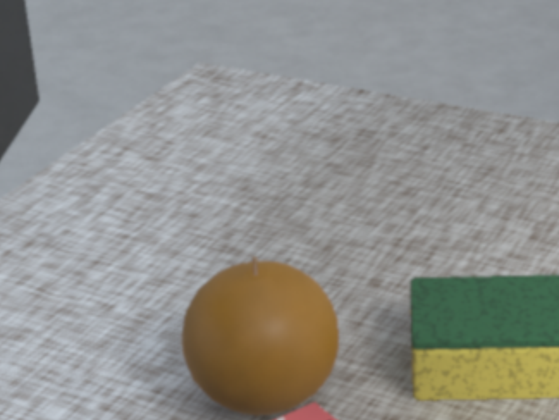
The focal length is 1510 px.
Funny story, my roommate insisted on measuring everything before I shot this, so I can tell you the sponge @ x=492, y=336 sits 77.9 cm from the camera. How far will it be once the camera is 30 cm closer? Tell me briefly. That comes to 47.9 cm.
